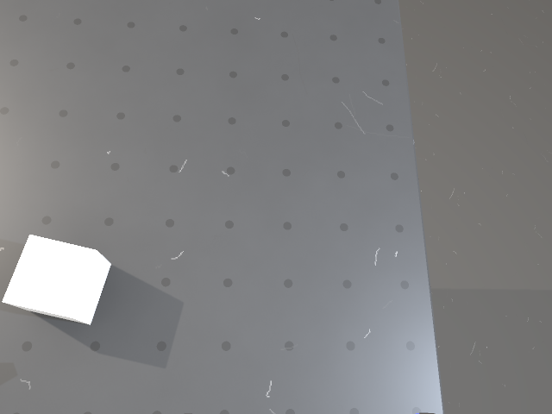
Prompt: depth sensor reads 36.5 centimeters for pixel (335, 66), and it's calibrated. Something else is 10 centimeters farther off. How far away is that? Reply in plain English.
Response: It works out to 46.5 centimeters.

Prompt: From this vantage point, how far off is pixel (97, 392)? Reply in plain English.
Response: Pixel (97, 392) sits 27.5 centimeters from the camera.

